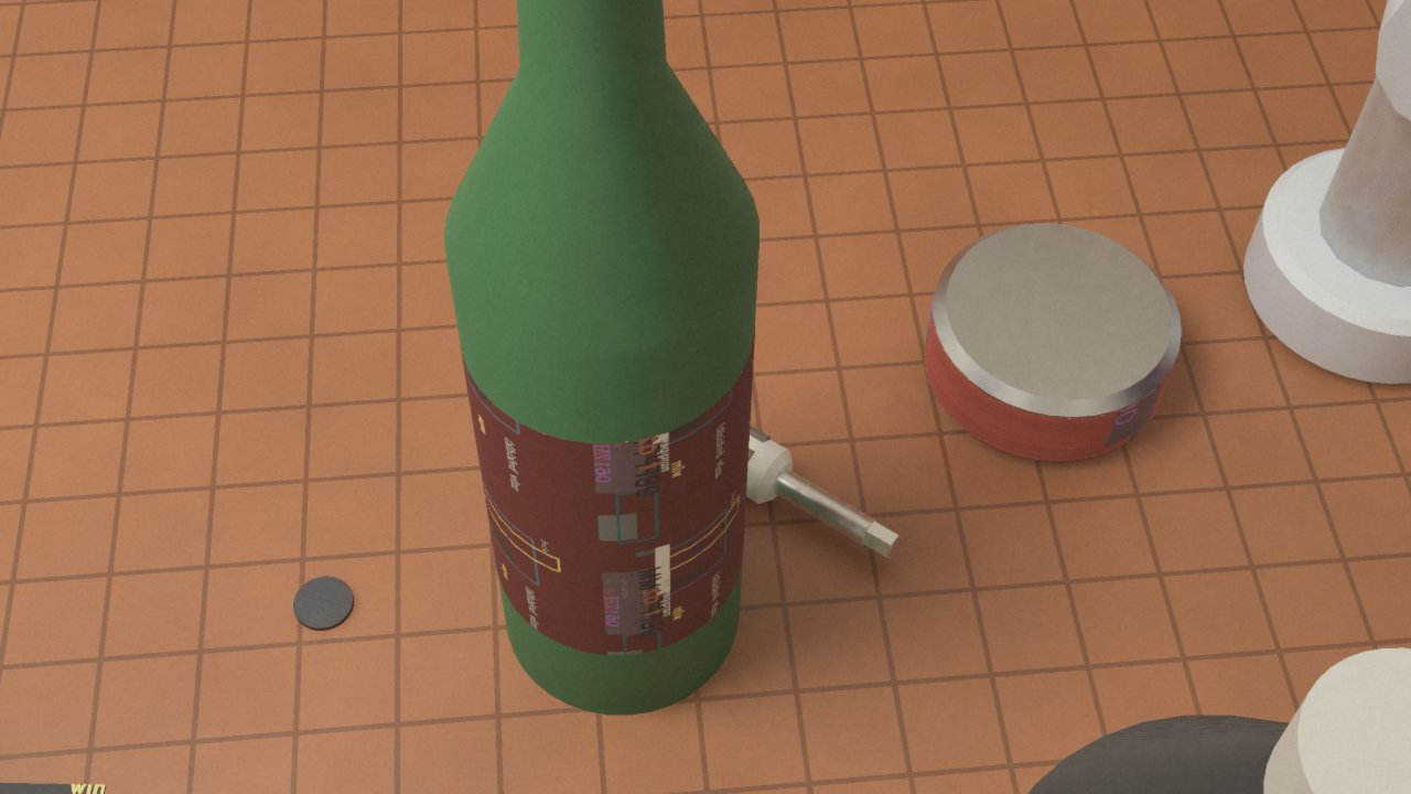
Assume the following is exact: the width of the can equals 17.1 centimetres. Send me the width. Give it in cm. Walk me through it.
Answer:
Physical span = 17.1 cm (from the question)
No estimate is needed, so the answer is 17.1 cm.
